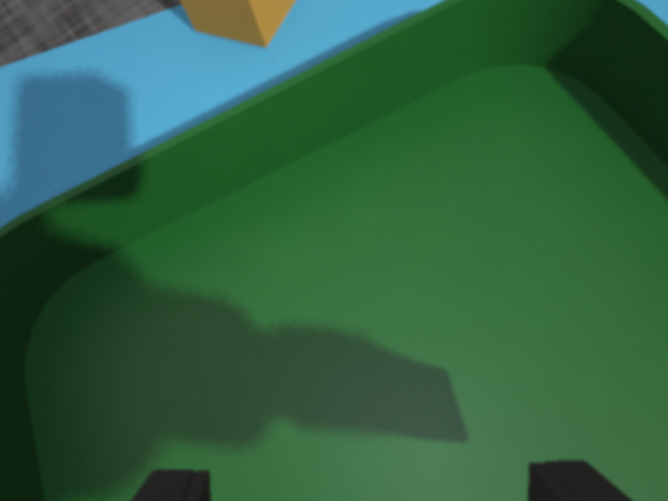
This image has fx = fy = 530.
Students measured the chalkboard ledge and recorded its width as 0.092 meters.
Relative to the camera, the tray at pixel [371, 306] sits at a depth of 0.16 meters.
